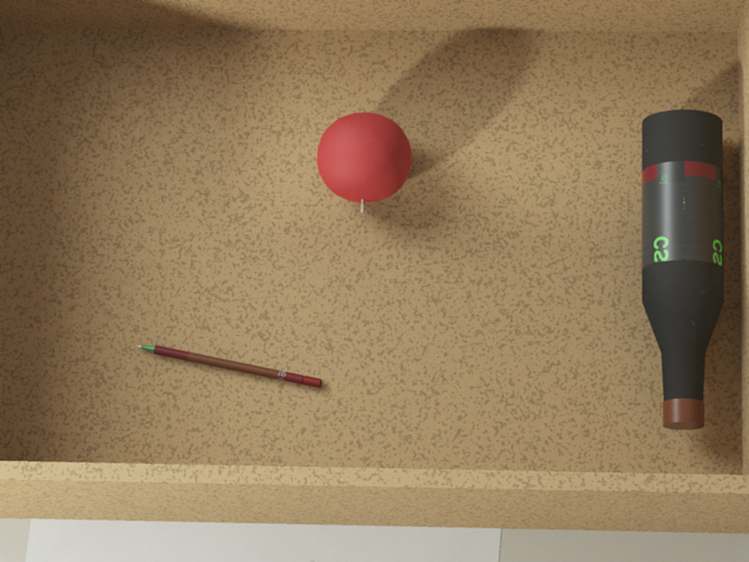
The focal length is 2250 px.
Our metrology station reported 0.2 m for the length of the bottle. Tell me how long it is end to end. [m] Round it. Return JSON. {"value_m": 0.2}
